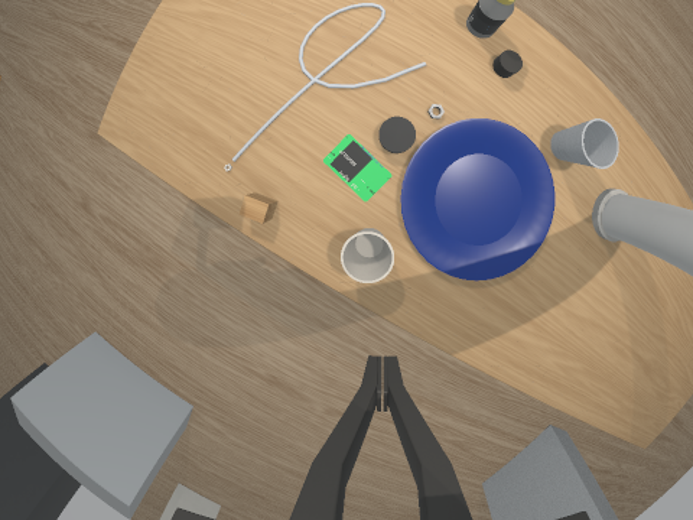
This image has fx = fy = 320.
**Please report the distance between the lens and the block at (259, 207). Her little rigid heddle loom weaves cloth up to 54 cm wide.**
42.2 cm

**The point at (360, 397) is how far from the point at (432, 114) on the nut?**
39 cm

